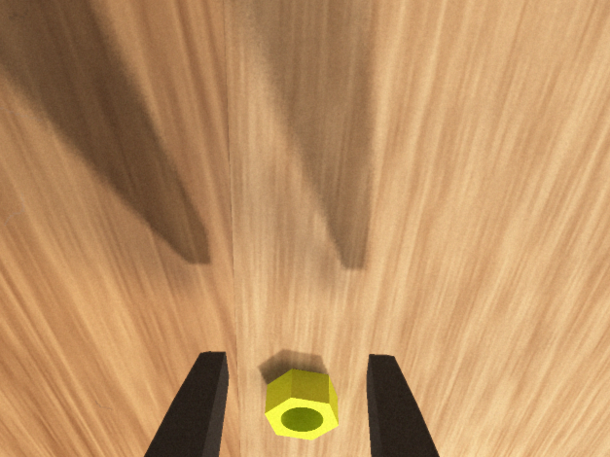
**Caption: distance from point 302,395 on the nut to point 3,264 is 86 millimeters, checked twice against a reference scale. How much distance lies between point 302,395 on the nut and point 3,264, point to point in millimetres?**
86 millimeters.

